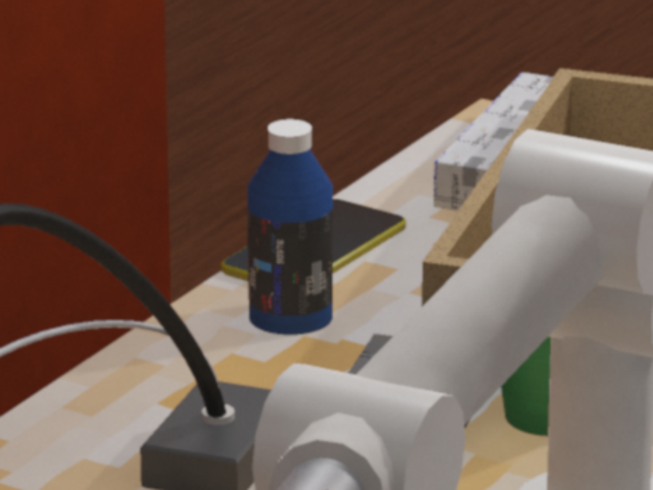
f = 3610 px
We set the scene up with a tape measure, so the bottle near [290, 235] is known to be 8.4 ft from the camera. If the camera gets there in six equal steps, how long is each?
That would be 1.4 ft.
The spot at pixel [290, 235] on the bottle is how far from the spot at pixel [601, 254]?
Straight line: 1.5 ft.
